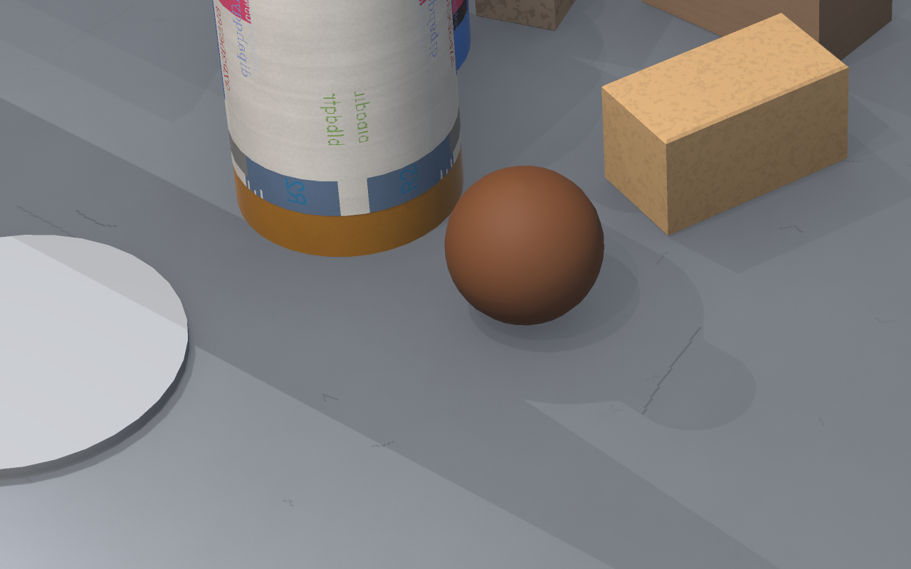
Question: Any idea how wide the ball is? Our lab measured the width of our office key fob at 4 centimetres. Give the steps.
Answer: Distance from the camera: about 95.7 cm
Opposite edges: (444, 245), (603, 245)
Size in the image = 603 - 444 = 159 px
Focal length: about 3510 px
Real size = distance from the camera * size in the image / focal length = 95.7 * 159 / 3510 = 4.3 cm
